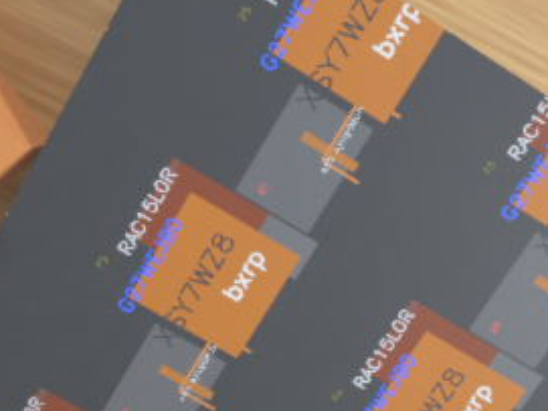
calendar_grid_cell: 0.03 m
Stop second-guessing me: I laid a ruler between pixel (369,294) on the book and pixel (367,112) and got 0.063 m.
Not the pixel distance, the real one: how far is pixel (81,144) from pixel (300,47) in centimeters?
~7.9 centimetres
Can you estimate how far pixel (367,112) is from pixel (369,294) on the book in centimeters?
6.3 centimetres
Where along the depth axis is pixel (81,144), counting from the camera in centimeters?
~22.9 centimetres
